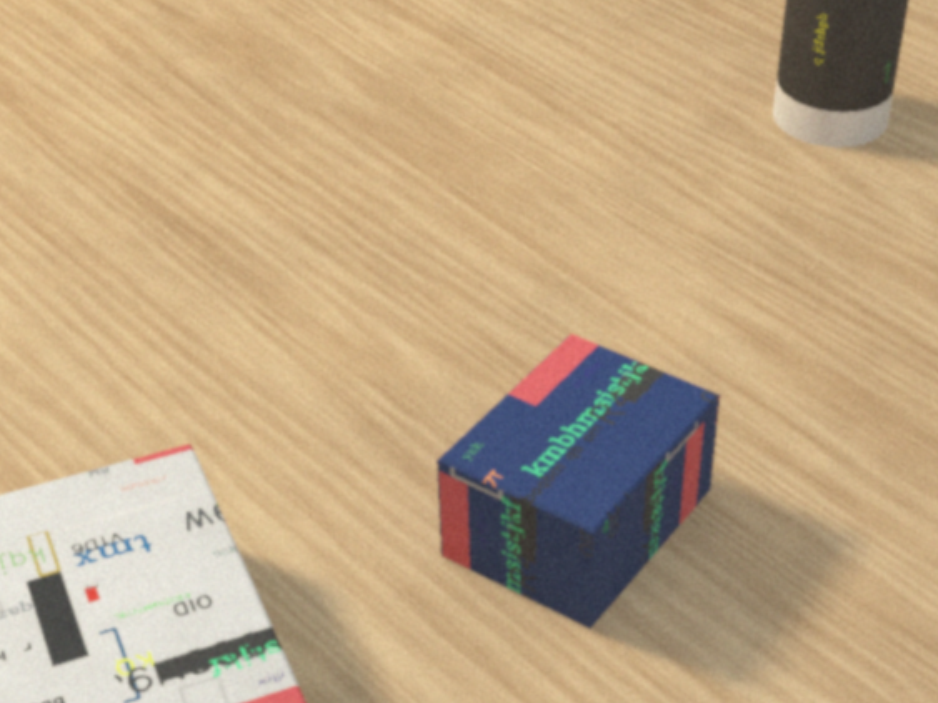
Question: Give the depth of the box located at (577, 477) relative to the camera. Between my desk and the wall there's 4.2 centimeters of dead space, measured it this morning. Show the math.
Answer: Actual span ≈ 7.6 cm
Endpoints: (485, 577), (662, 372)
Span in pixels = sqrt((662 - 485)^2 + (577 - 372)^2) = 271 px
Focal length ≈ 1690 px
Depth = focal length * actual span / span in pixels = 1690 * 7.6 / 271 = 47.4 cm
